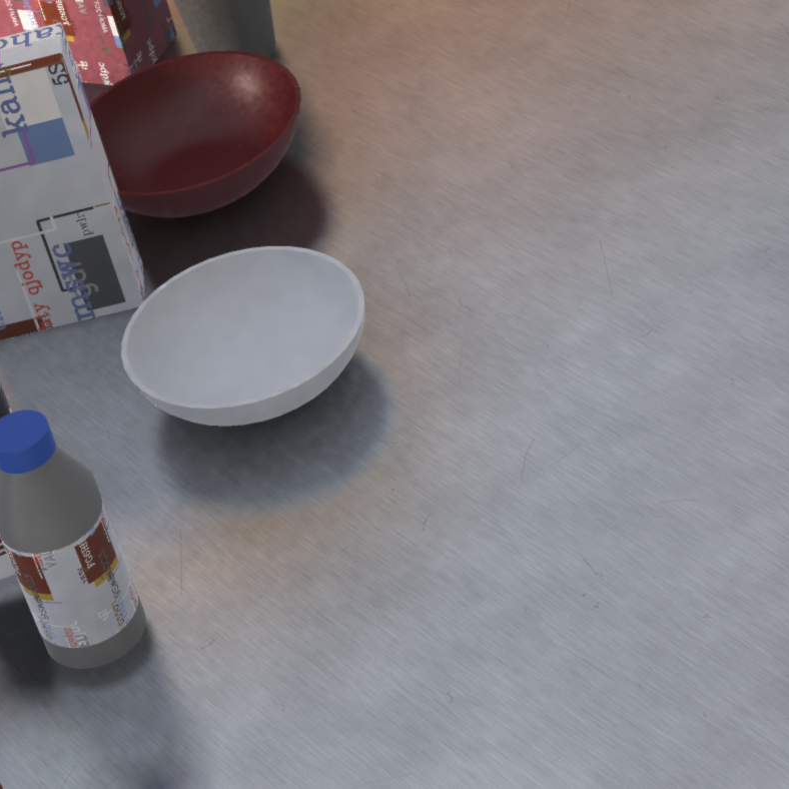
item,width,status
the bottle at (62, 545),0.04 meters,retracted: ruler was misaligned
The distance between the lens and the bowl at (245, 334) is 1.46 meters.
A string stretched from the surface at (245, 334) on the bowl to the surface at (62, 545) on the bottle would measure 0.25 meters.
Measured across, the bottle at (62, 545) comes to 0.05 meters.
